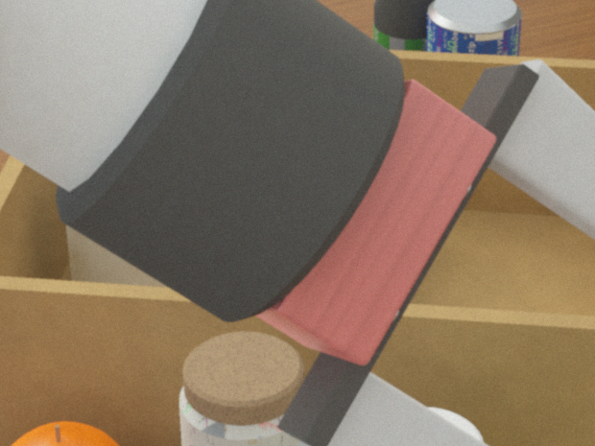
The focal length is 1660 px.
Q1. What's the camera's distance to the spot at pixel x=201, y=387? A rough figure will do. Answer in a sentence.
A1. I'd estimate 79 centimeters.

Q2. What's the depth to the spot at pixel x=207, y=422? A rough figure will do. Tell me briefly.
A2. Somewhere near 79 centimeters.

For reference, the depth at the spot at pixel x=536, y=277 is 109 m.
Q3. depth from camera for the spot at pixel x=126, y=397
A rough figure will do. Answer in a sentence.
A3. I'd say 91 centimeters.

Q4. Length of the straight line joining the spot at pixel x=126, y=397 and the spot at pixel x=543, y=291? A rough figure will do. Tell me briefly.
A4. Just about 31 centimeters.

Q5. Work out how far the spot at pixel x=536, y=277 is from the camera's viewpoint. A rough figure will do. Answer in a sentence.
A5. That 109 m doesn't fit this picture. I'd estimate 109 centimeters.

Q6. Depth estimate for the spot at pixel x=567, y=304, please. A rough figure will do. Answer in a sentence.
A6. It's roughly 107 centimeters from the lens.

